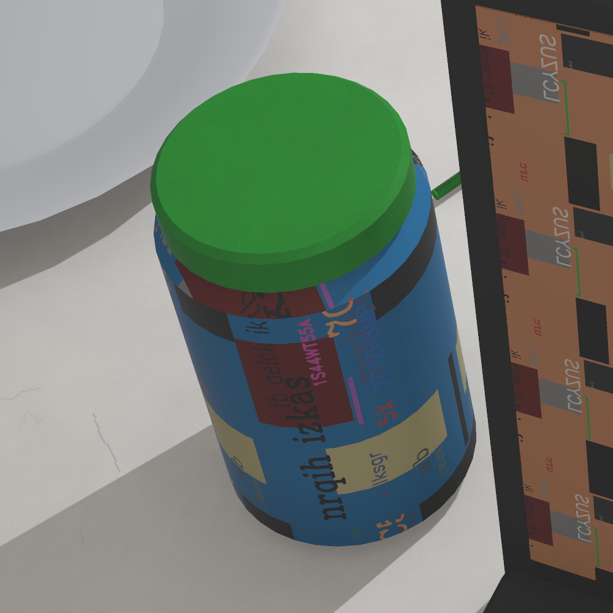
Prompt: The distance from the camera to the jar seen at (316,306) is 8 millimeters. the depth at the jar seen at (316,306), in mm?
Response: Roughly 626 millimeters. The 8 millimeters figure must have the wrong number or unit.

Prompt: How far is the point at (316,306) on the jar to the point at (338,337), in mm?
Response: around 13 millimeters

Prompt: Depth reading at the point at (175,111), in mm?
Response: around 822 millimeters

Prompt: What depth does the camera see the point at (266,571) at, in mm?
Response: around 710 millimeters

